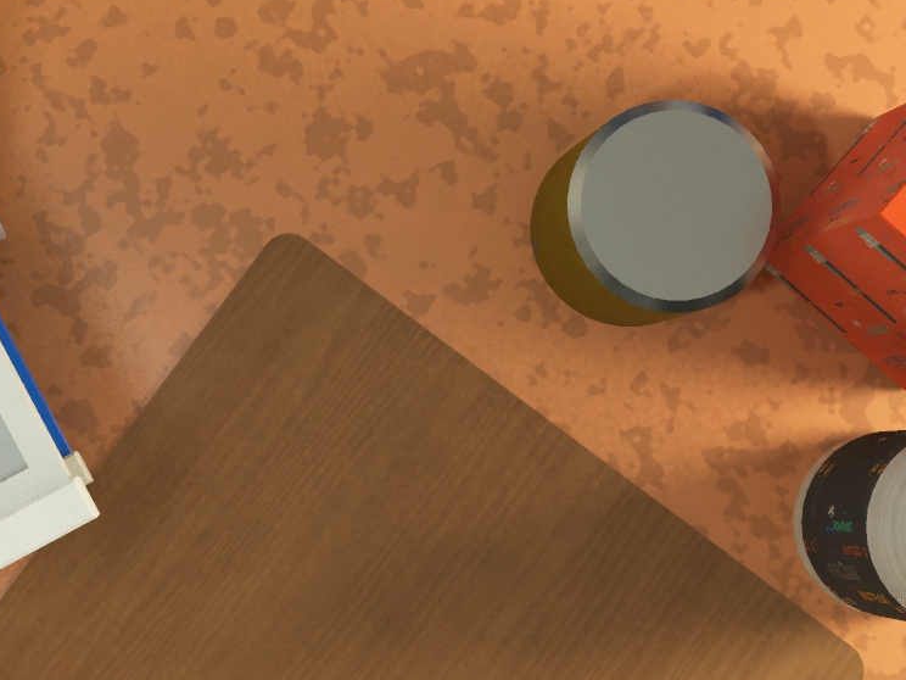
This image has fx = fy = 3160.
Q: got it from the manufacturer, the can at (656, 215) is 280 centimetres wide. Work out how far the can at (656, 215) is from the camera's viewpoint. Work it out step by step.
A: 280 centimetres can't be right, so I'll go by the picture.
Physical size ≈ 7.2 cm
Edge pixels: (617, 116), (691, 312)
Apparent size = √((691 − 617)² + (312 − 116)²) = 210 px
Depth = focal length × physical size / apparent size = 3160 × 7.2 / 210 = 108.3 cm
